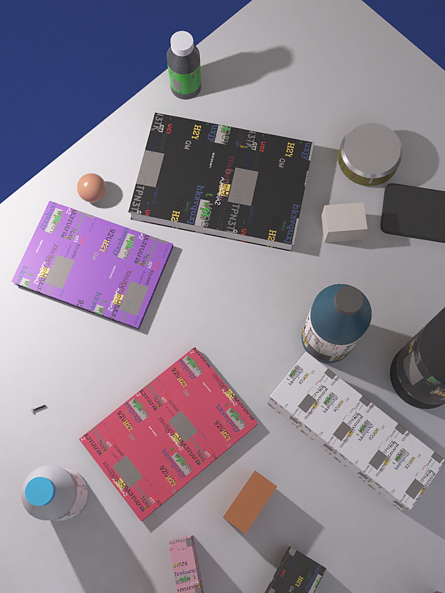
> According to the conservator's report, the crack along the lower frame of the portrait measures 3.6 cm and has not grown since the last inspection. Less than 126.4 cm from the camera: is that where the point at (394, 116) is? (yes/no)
Yes
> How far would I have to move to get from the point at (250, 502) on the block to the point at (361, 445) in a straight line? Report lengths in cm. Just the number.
14.8
